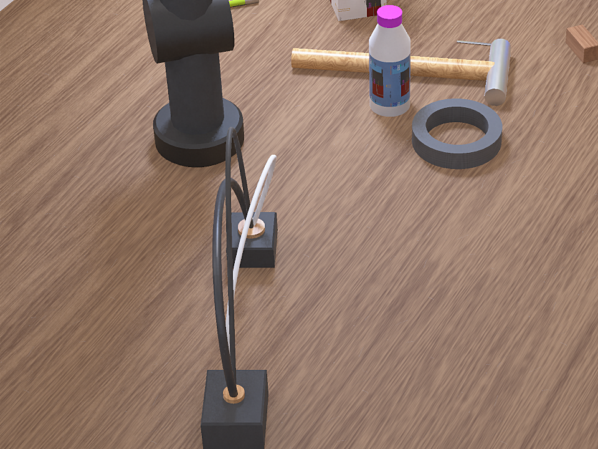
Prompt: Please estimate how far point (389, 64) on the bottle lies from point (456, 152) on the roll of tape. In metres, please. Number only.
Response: 0.14

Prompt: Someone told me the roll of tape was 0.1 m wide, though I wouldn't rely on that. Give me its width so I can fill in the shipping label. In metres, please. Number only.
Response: 0.11

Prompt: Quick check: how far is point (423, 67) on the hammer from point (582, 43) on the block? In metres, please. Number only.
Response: 0.21

